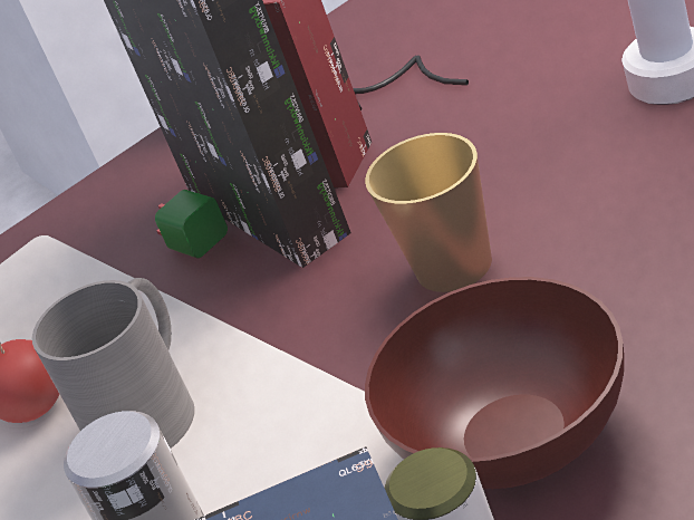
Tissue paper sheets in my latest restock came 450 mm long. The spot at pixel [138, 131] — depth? 2484 mm.
